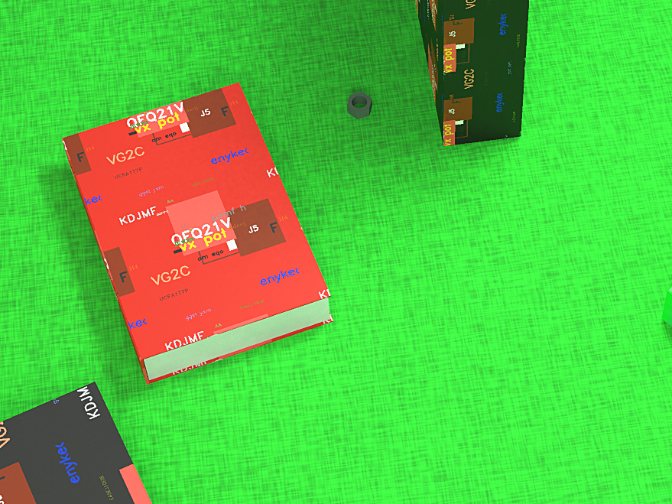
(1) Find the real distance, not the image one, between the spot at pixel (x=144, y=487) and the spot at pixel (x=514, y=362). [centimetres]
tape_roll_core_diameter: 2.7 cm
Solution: 25.2
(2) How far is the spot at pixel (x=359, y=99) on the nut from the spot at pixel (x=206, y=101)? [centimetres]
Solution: 11.1
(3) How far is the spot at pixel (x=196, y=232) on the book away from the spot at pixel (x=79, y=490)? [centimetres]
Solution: 19.6
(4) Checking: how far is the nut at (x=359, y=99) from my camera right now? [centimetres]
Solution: 129
